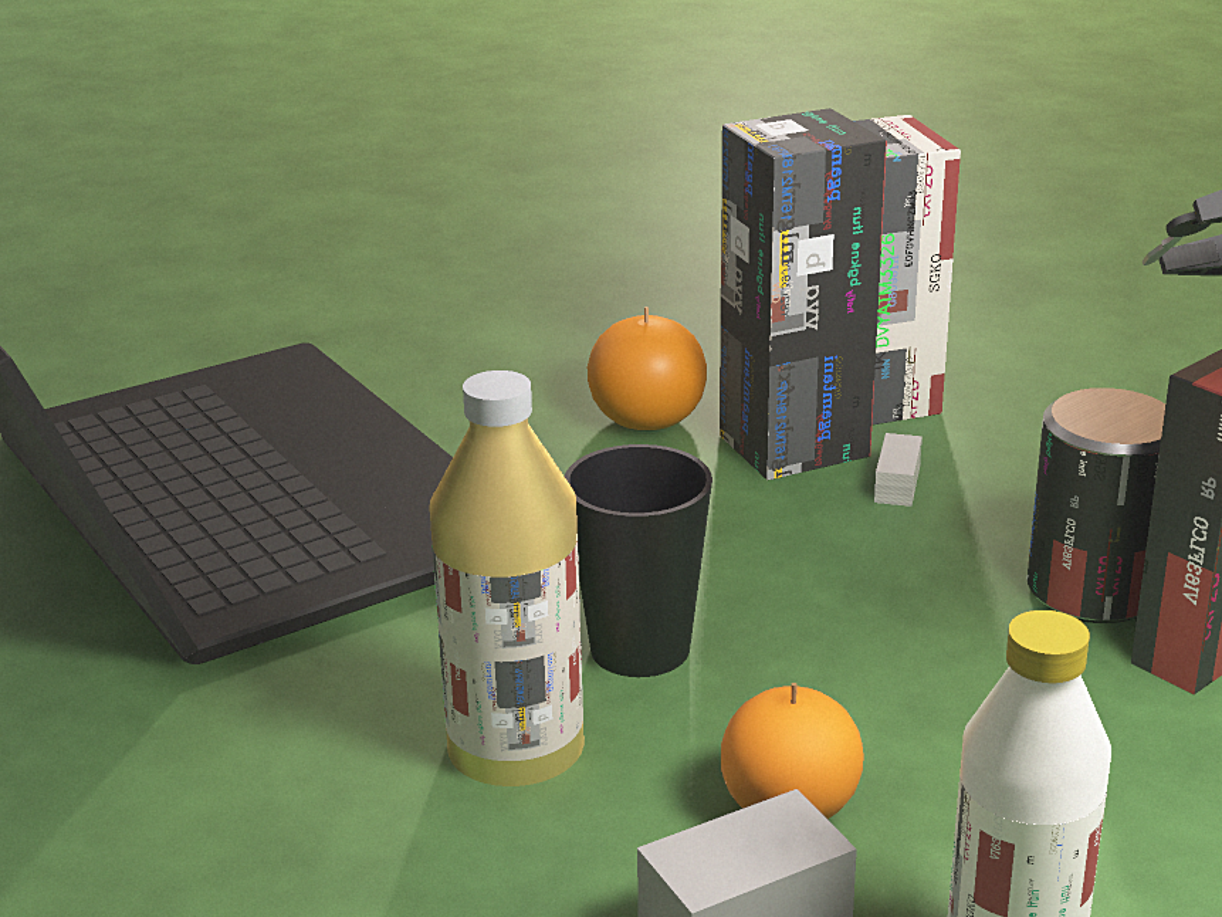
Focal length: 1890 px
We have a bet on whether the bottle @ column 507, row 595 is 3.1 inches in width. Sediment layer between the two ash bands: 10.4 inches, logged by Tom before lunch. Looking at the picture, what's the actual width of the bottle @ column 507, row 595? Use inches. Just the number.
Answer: 2.6
